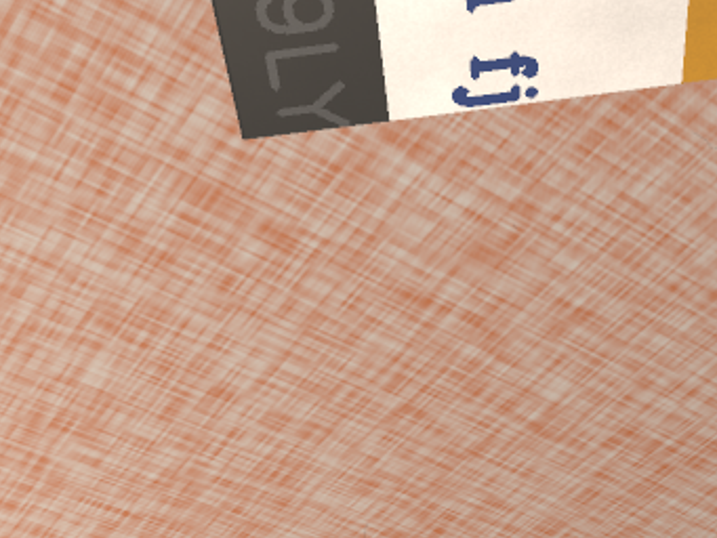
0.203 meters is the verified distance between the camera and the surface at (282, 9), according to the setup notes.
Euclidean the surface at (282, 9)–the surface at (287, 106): 0.02 meters
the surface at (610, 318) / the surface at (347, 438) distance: 0.096 meters
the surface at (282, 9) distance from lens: 0.203 meters
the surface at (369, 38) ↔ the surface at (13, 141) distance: 0.131 meters
